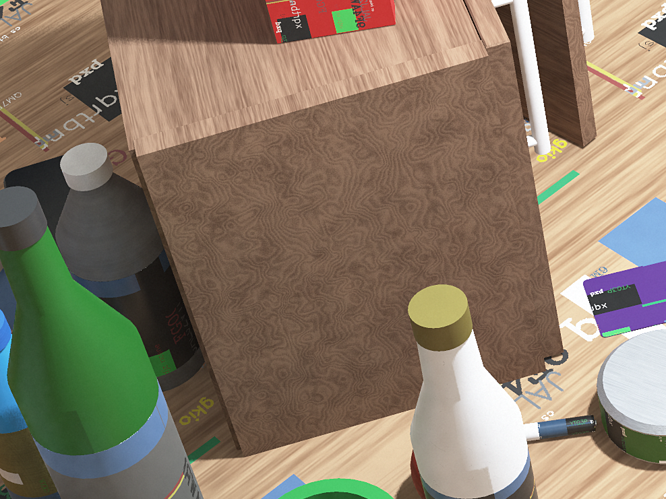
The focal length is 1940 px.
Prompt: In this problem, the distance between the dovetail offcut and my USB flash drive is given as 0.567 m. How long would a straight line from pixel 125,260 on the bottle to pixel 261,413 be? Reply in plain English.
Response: Roughly 0.127 m.

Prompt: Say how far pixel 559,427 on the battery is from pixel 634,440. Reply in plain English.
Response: Around 0.053 m, point to point.

